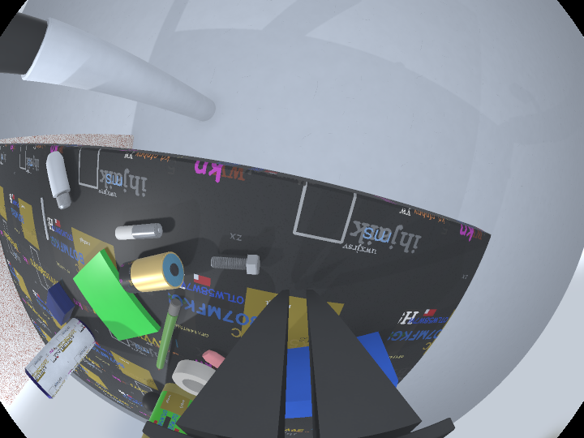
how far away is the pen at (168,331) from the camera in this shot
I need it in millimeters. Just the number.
153

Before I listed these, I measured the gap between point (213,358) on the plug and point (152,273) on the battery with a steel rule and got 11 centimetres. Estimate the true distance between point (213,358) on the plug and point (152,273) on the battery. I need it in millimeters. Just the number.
110

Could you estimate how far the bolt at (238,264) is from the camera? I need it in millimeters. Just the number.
134

